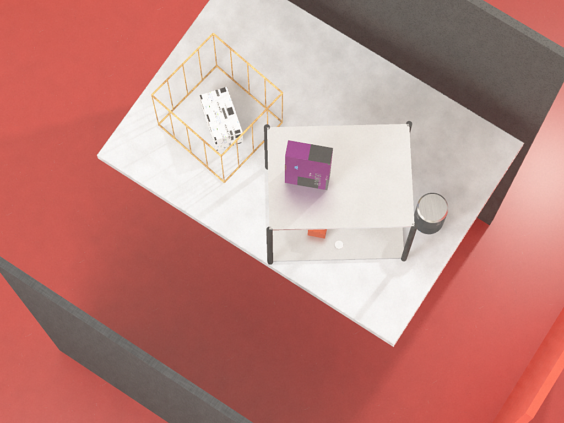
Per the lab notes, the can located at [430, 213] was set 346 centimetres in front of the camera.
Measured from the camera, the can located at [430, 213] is 346 centimetres away.
